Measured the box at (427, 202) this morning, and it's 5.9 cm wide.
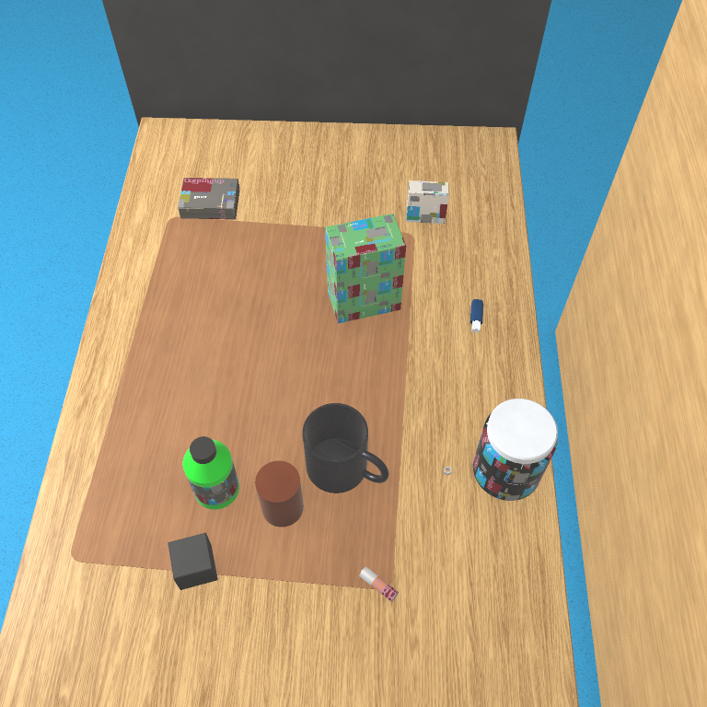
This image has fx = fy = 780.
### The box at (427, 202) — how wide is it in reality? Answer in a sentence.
The box at (427, 202) has a width of 5.9 cm.

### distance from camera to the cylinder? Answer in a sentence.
The depth of the cylinder is 90.4 cm.

